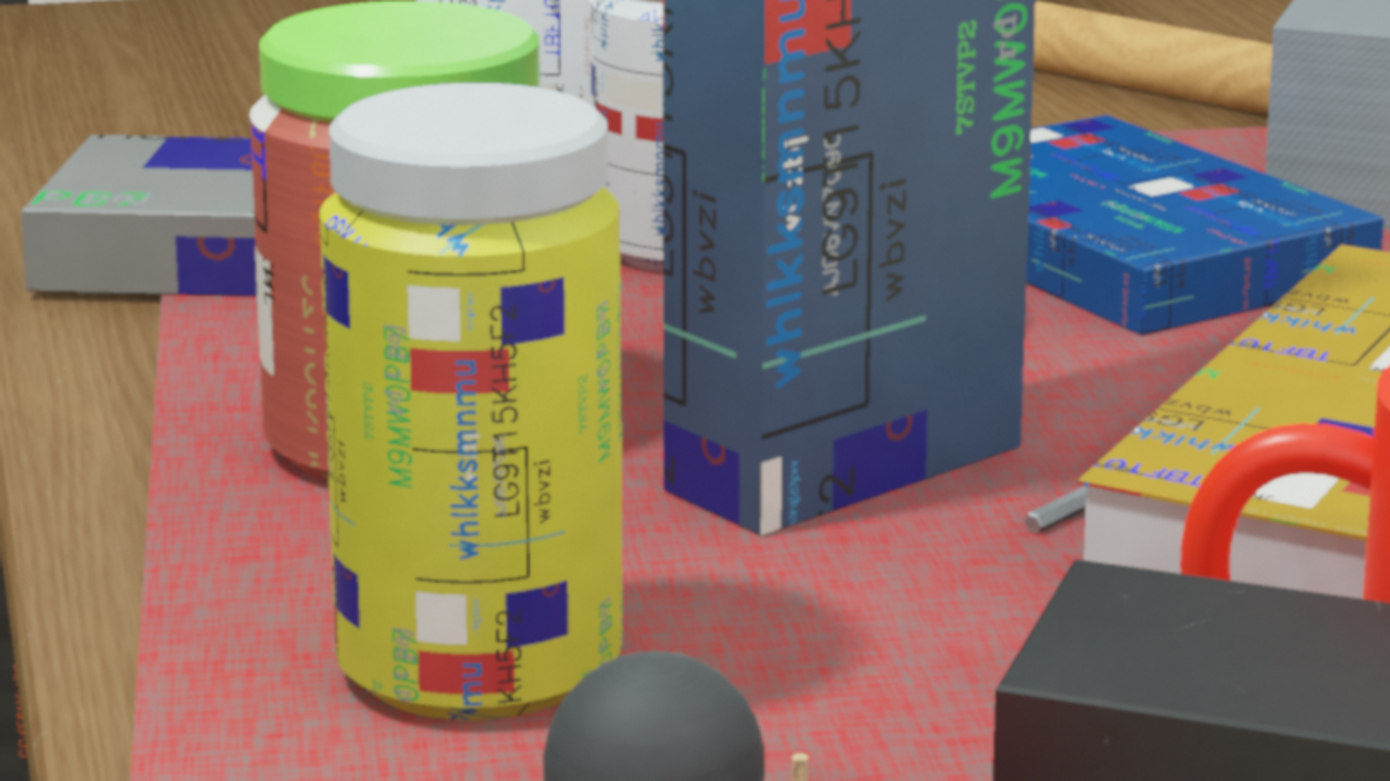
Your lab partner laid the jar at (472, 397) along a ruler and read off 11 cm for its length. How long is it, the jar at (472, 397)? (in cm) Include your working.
Physical size ≈ 11.0 cm (as stated)
There's nothing to calculate: the length is 11.0 cm.
